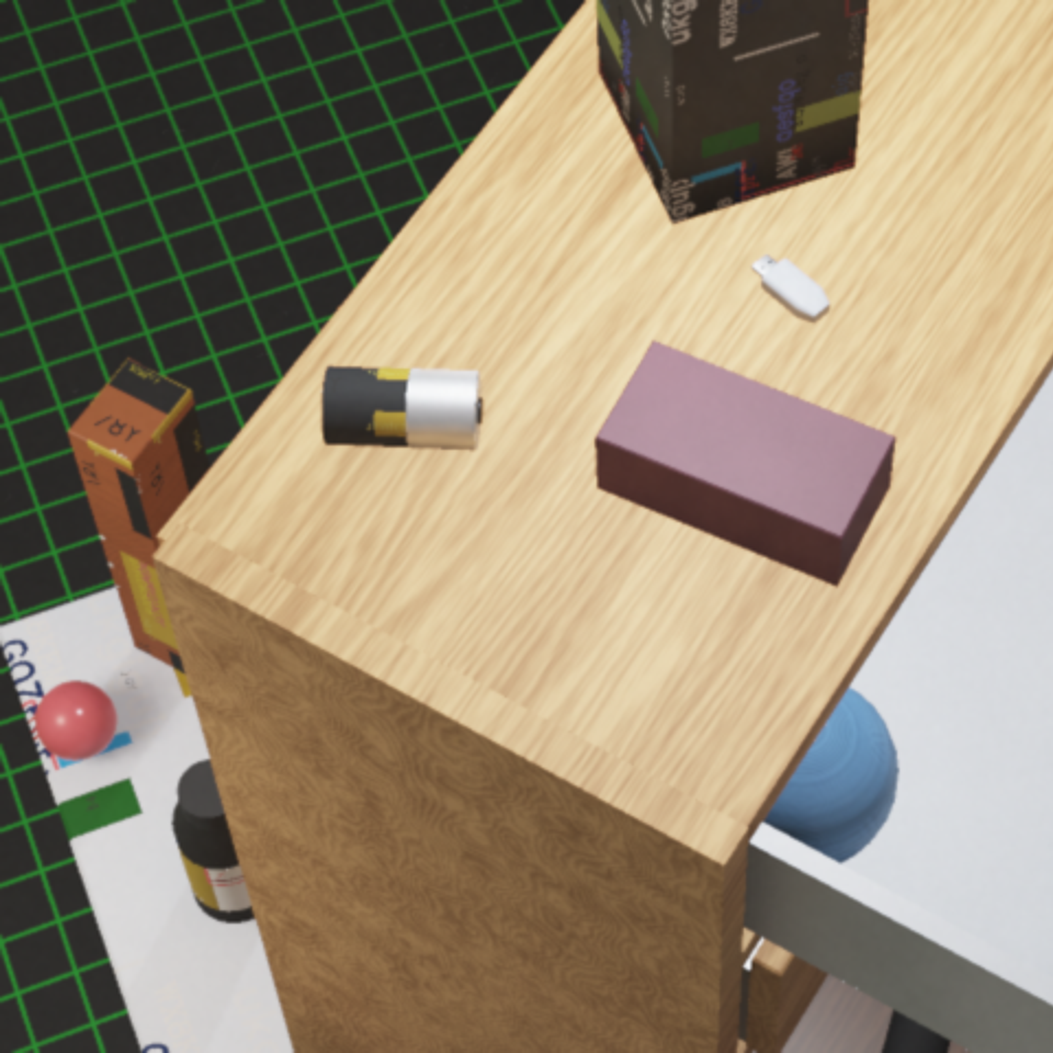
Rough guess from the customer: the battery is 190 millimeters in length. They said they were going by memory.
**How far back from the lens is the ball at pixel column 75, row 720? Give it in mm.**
about 1477 millimeters

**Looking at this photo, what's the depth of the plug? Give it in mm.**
about 1025 millimeters

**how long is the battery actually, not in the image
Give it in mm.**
about 52 millimeters

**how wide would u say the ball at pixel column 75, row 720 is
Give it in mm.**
about 38 millimeters

